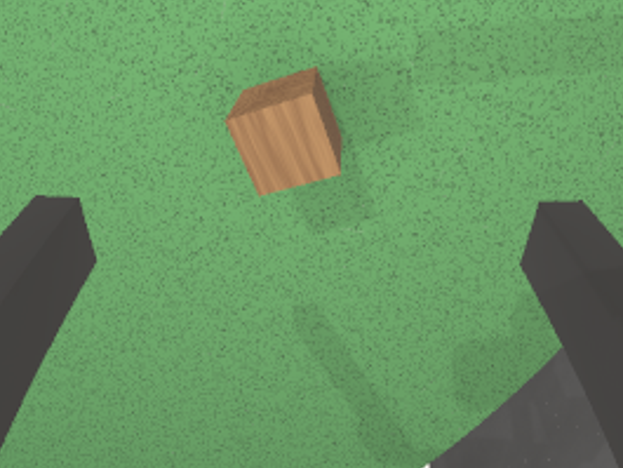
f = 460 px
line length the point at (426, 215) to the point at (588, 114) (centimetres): 9
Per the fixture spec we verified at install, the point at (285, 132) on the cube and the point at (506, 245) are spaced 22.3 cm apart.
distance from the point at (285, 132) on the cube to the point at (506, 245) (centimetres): 22.3
